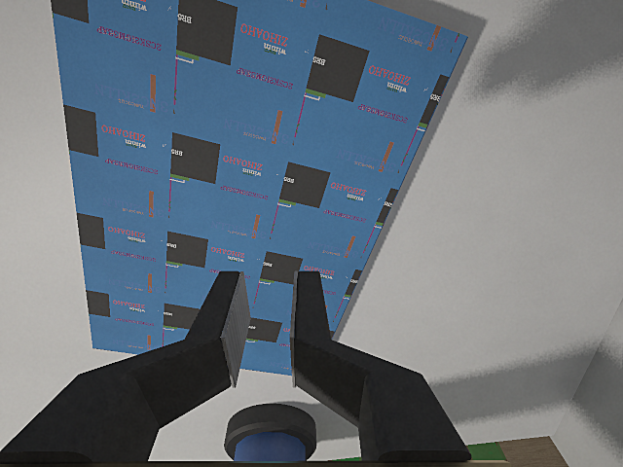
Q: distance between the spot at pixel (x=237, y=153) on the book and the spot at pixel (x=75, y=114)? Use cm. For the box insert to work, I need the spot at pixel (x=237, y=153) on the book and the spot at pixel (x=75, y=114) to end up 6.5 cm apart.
About 7.6 cm.
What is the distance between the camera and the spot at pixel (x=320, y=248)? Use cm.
About 19.1 cm.
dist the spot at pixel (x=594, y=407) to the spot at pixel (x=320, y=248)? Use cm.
About 30.8 cm.
